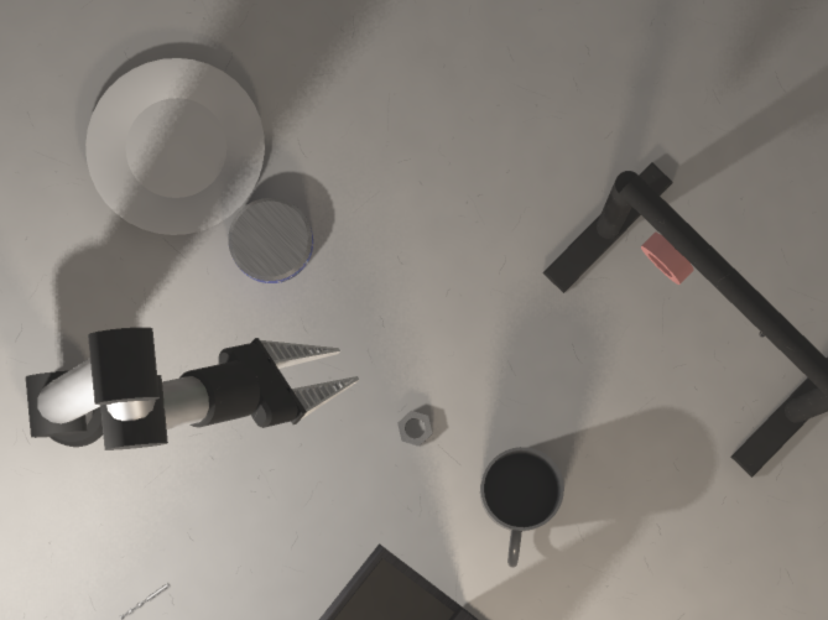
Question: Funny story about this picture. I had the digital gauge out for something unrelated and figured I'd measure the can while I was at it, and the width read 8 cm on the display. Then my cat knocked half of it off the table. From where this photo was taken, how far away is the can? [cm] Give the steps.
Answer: Actual size ≈ 8.0 cm (your figure)
Edges: (241, 270), (300, 211)
Apparent size = √((300 − 241)² + (270 − 211)²) = 83 px
Focal length ≈ 2720 px
Depth = focal length × actual size ÷ apparent size = 2720 × 8.0 ÷ 83 = 262.2 cm
